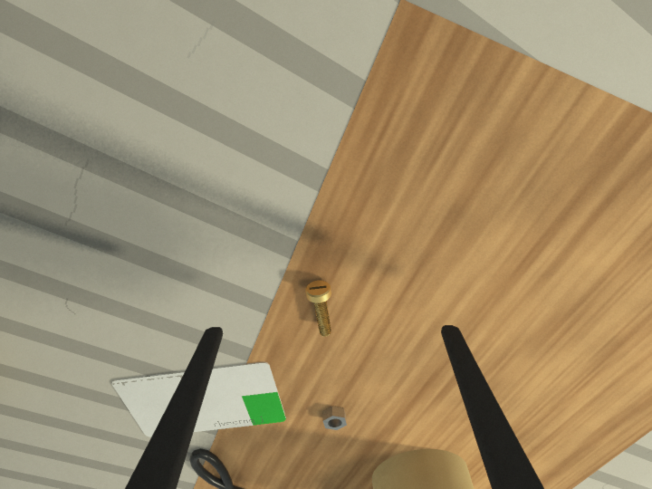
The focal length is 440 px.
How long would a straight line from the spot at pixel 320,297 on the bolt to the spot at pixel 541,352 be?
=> 0.131 m.
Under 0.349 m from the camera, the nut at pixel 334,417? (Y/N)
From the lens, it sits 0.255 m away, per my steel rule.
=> Y.
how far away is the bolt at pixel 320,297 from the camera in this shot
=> 0.195 m.
